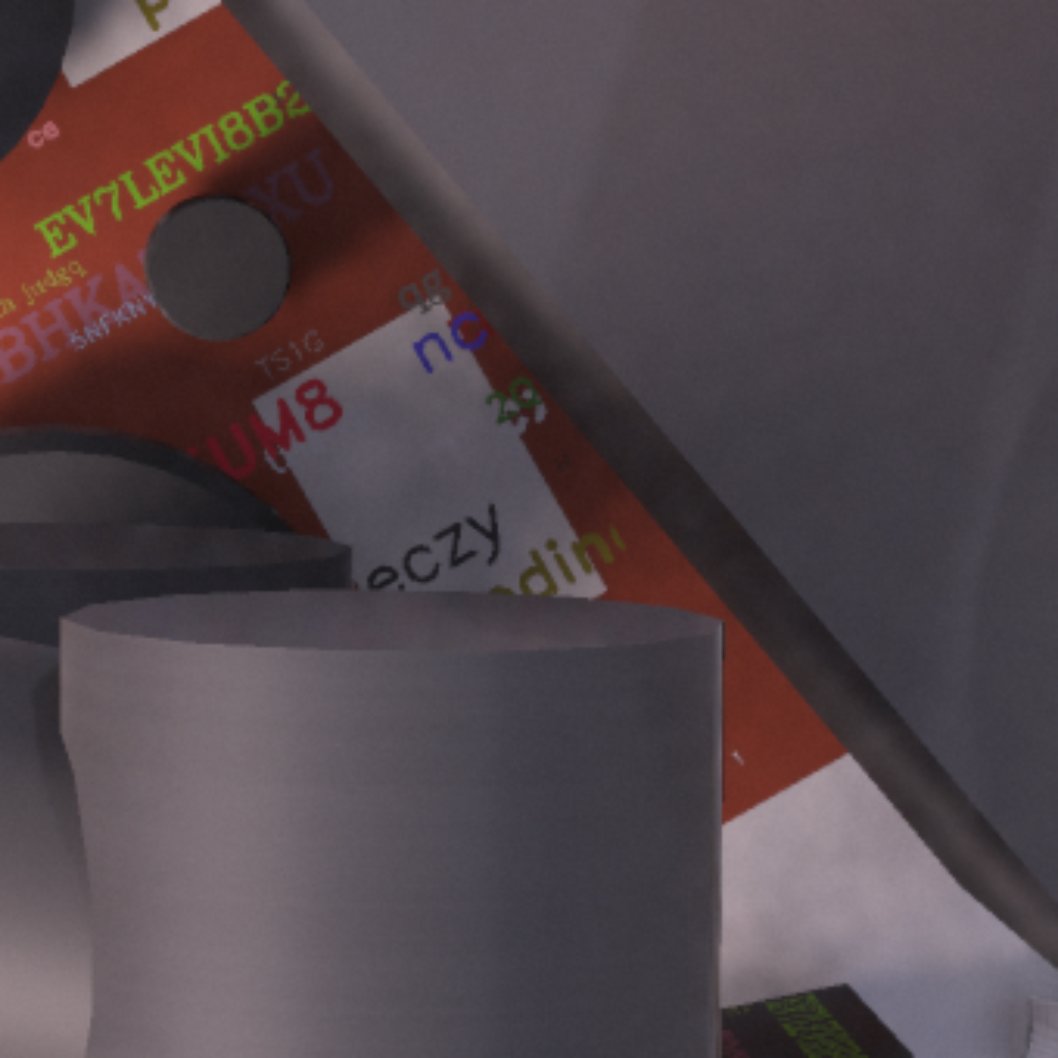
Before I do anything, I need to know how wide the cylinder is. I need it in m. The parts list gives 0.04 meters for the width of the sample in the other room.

0.03 meters

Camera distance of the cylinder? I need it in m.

1.26 meters

